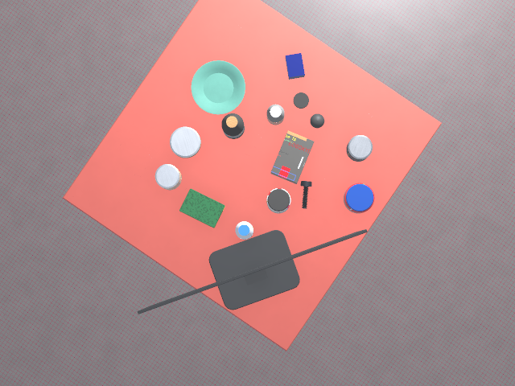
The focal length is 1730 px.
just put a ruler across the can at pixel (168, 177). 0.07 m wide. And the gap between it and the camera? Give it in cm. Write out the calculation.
True size: about 7.0 cm (given)
Edge pixels: (158, 167), (177, 186)
Size in the image = sqrt((177 - 158)^2 + (186 - 167)^2) = 27 px
Distance from the camera = focal length * true size / size in the image = 1730 * 7.0 / 27 = 448.5 cm
